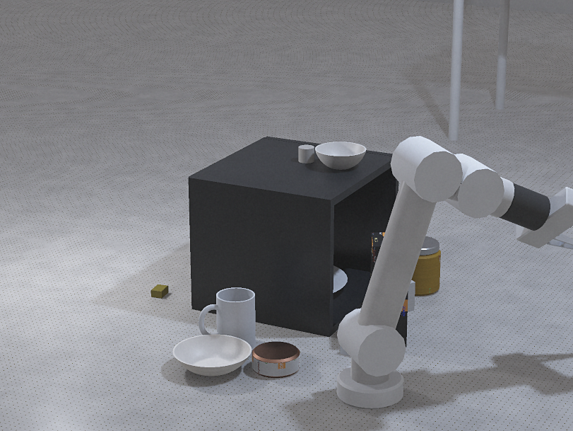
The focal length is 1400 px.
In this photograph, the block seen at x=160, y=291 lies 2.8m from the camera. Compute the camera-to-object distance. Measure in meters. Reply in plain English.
The depth is 2.8m.
